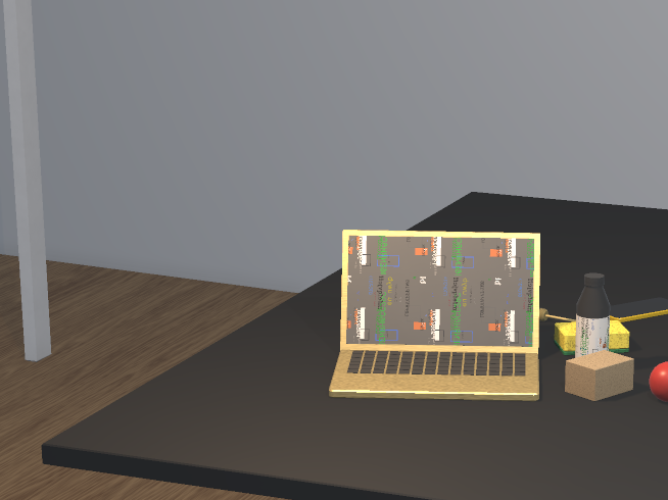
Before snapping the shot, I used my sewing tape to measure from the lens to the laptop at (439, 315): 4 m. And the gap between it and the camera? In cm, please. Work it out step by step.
Depth = 400.0 cm, as given
Answer: 400.0 cm
